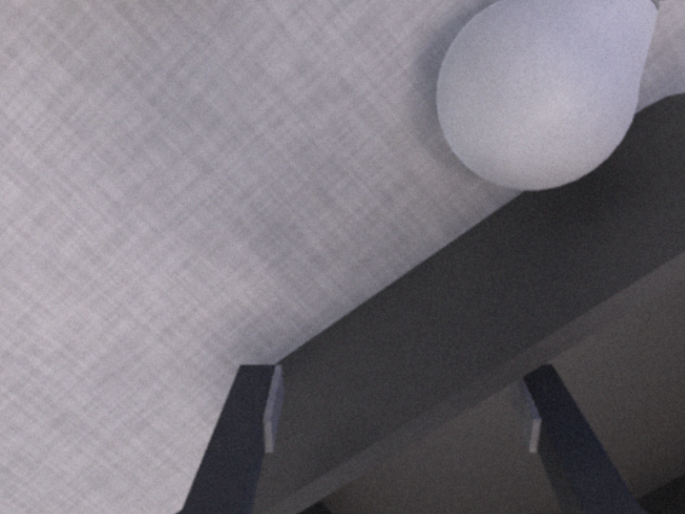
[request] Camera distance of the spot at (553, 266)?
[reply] 138mm
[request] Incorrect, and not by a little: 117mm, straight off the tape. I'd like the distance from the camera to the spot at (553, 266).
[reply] 117mm
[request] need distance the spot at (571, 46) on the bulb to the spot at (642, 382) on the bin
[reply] 115mm
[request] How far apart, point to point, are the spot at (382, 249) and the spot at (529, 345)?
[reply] 68mm
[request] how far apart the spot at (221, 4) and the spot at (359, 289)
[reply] 85mm
